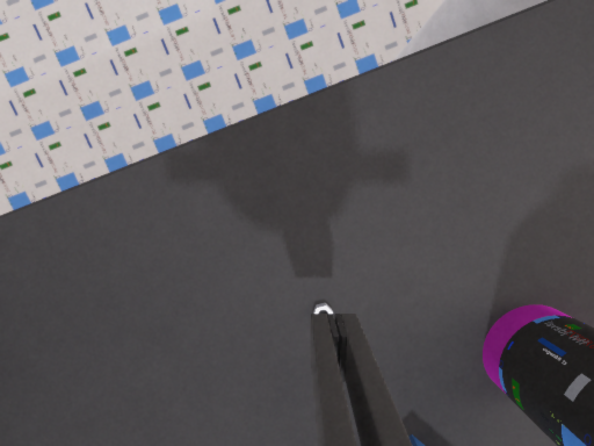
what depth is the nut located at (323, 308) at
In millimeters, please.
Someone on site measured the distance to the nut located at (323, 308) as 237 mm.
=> 237
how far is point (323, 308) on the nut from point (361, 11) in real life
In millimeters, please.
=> 1519
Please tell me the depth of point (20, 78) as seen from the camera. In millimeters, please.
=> 1370
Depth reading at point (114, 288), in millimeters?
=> 239
